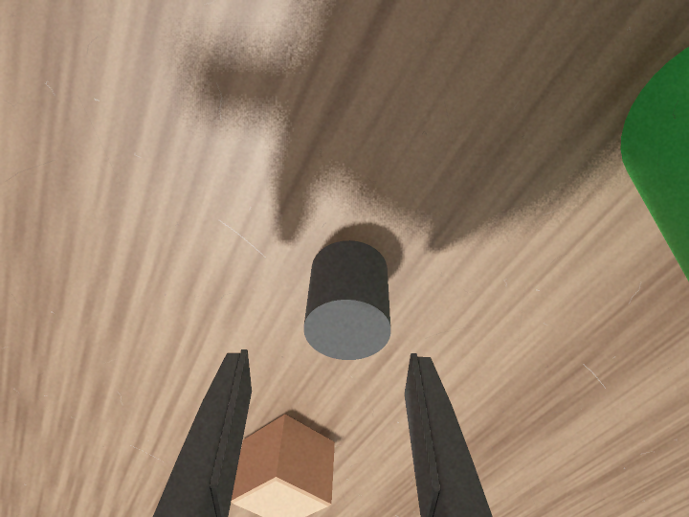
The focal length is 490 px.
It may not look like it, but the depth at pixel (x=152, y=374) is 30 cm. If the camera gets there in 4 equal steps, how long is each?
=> That would be 7.5 cm.
